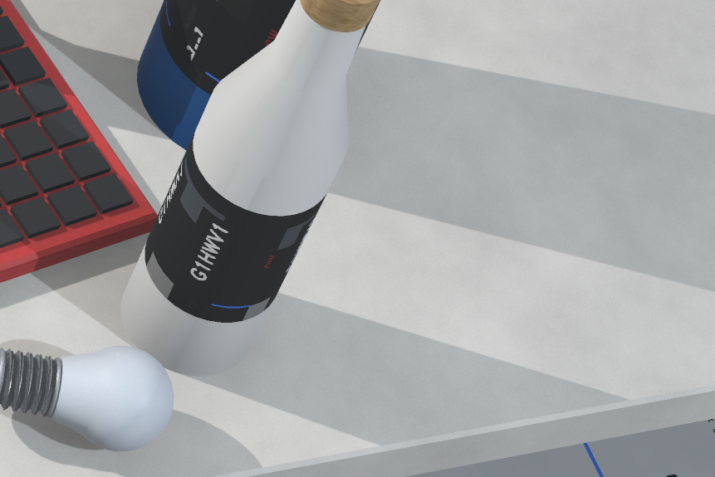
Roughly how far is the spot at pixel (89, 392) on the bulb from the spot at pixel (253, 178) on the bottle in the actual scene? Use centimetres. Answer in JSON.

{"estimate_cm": 12}

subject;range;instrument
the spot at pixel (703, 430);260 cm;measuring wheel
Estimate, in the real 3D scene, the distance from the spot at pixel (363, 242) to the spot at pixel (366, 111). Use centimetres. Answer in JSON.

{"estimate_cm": 7}

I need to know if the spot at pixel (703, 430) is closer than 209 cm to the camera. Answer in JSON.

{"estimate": false}

